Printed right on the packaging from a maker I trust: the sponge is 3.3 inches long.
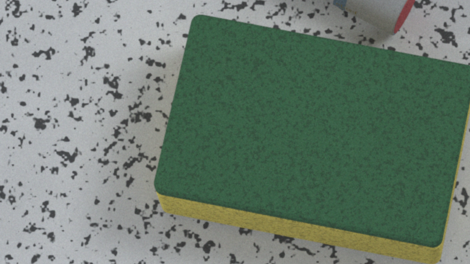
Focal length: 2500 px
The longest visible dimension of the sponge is 3.3 inches.
